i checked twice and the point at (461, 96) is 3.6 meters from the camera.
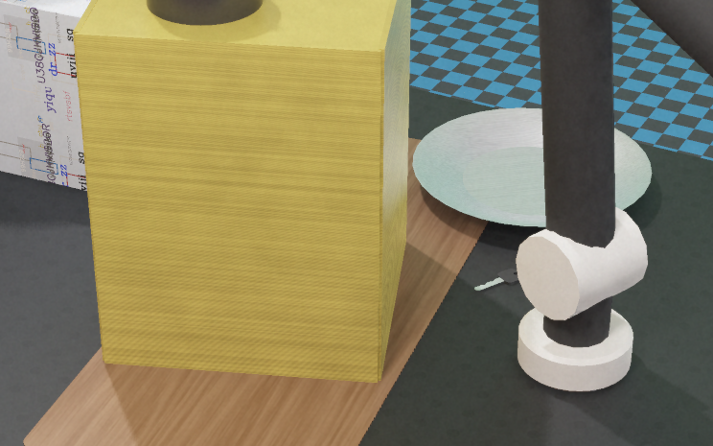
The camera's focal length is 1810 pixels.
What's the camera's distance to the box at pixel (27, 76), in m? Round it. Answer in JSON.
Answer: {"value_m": 1.7}
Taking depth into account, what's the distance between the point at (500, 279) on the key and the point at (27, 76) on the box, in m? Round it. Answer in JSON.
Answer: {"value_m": 0.5}
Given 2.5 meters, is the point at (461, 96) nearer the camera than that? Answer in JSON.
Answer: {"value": false}
